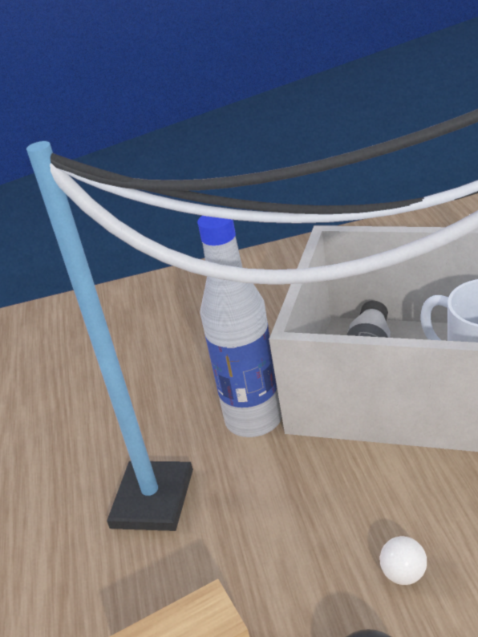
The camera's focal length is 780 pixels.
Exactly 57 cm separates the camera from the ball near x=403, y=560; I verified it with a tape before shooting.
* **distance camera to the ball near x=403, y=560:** 57 cm
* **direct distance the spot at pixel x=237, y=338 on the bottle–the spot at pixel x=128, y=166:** 258.7 cm
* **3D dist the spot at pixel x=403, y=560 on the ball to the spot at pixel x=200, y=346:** 36.7 cm
